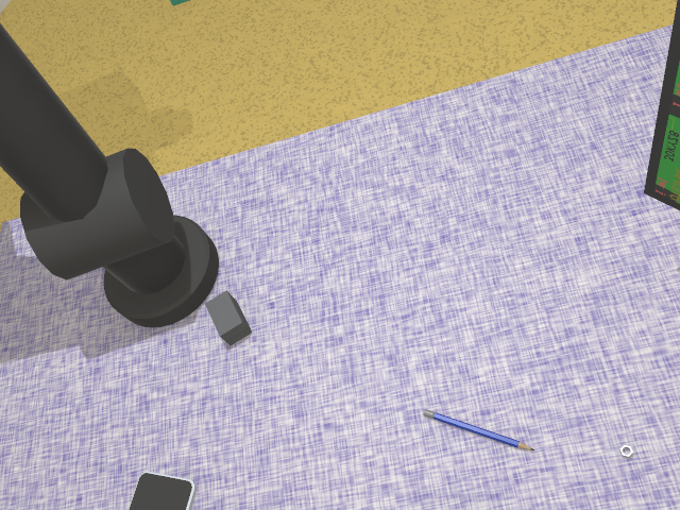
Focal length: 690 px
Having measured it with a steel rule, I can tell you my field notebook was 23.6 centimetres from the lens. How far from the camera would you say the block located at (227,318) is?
about 78.4 centimetres
